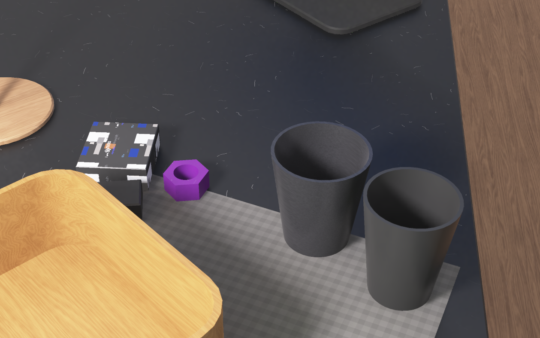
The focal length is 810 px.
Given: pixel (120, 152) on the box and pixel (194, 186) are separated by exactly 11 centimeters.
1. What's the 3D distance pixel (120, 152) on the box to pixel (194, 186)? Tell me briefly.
Straight line: 11 centimeters.
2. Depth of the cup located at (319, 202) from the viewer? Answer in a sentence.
The camera is 86 centimeters from the cup located at (319, 202).
